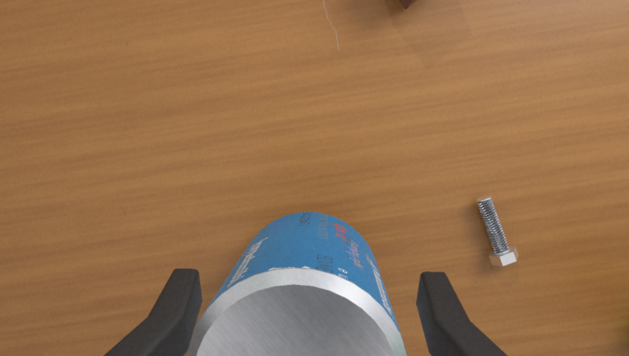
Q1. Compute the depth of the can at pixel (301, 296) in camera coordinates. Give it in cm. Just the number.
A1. 15.5

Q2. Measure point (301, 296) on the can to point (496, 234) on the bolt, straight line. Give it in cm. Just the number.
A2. 13.8

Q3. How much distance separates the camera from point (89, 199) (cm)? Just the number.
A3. 26.6

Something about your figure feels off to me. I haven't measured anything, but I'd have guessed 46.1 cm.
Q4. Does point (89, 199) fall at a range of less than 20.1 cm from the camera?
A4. Nope

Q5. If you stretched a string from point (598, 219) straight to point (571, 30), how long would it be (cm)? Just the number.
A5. 9.9

